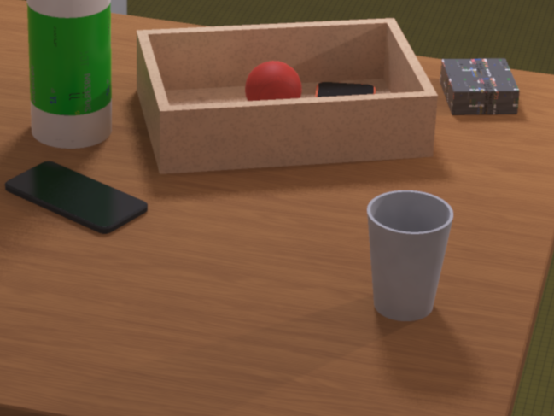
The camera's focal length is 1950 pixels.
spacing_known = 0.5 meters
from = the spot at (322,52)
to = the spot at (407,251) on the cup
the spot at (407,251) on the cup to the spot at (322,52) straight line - 0.5 meters
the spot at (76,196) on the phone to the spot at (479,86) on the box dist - 0.5 meters
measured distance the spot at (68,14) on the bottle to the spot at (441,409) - 0.6 meters
